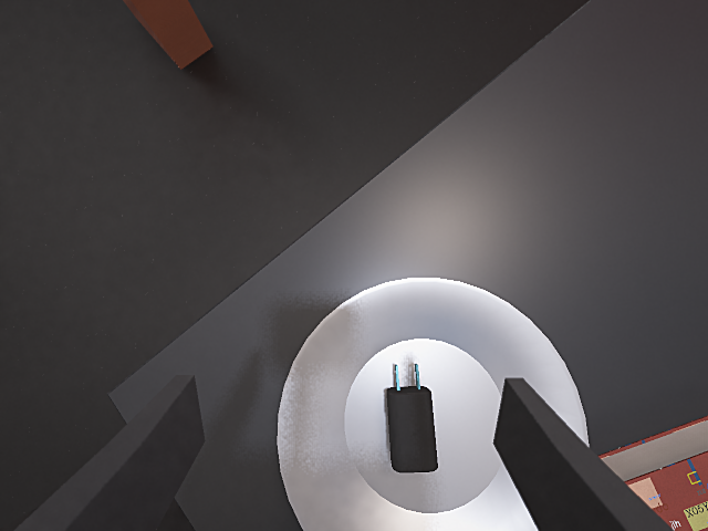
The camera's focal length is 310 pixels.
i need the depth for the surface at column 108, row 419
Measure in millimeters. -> 992 millimeters.
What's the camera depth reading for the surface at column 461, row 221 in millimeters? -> 228 millimeters.
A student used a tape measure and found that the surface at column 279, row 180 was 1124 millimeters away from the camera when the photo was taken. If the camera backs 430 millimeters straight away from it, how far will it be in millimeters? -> 1554 millimeters.
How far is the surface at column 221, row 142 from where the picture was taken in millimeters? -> 1161 millimeters.
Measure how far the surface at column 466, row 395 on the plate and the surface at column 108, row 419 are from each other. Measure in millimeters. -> 1235 millimeters.
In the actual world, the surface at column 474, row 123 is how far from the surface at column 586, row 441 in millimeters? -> 227 millimeters.
